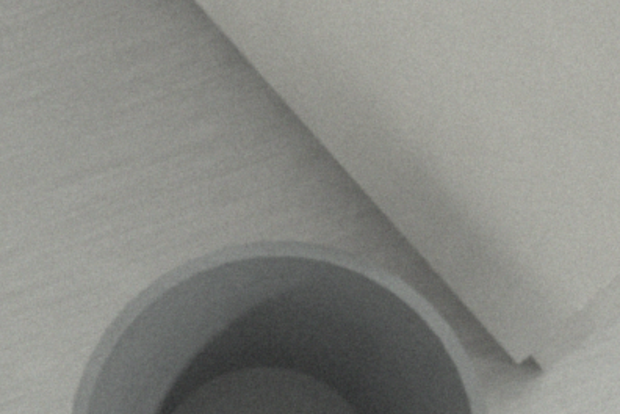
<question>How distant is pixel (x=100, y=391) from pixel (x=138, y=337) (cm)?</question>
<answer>1.4</answer>
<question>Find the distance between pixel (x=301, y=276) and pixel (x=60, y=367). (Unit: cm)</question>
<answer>8.9</answer>
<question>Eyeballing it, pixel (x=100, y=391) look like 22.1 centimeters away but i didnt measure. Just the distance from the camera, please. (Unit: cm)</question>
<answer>51.8</answer>
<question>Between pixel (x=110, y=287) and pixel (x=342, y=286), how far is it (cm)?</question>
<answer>8.8</answer>
